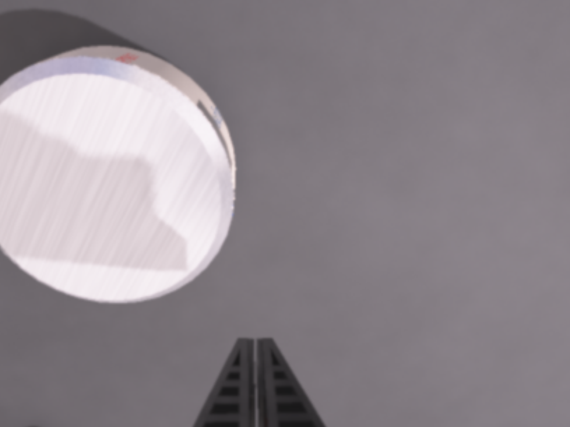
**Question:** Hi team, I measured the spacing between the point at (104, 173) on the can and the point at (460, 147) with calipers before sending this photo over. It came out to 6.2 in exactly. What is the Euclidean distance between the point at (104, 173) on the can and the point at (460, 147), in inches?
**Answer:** 6.2

